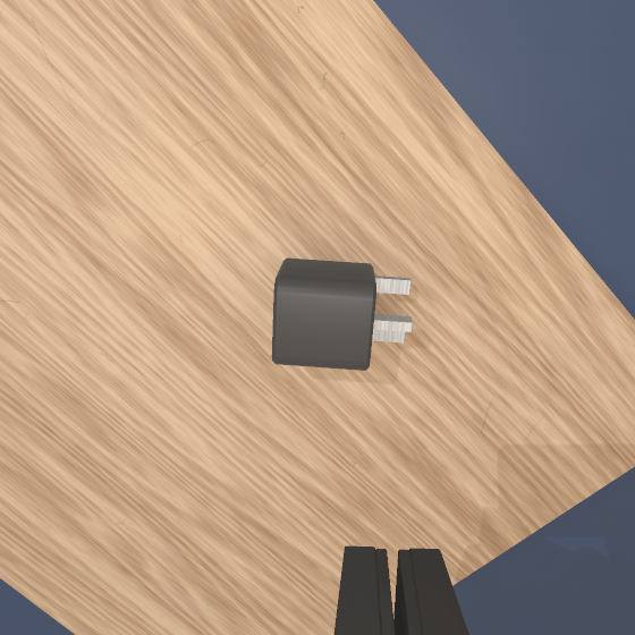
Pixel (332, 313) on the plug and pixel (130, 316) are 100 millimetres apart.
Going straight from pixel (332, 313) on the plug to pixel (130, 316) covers 100 millimetres.
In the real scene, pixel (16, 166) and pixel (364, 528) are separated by 230 millimetres, point to point.
